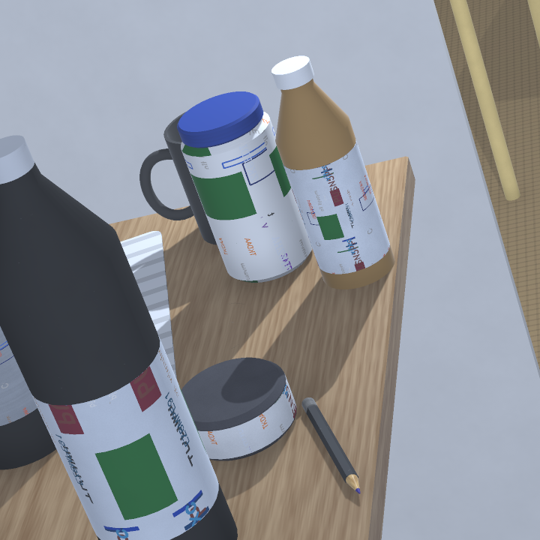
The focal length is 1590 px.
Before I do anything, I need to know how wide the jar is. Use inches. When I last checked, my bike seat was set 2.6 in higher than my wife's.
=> Maybe 2.9 in.
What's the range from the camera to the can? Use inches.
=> Roughly 43.9 in from the viewpoint.
